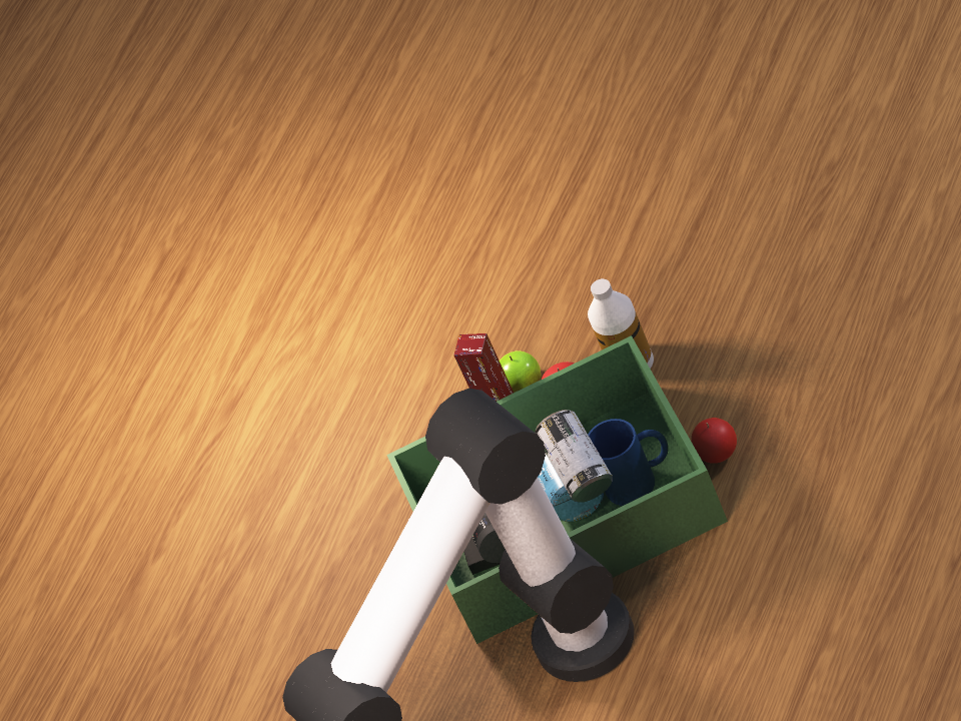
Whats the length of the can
13 cm
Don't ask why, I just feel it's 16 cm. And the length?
13 cm
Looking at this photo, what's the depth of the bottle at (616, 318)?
490 cm
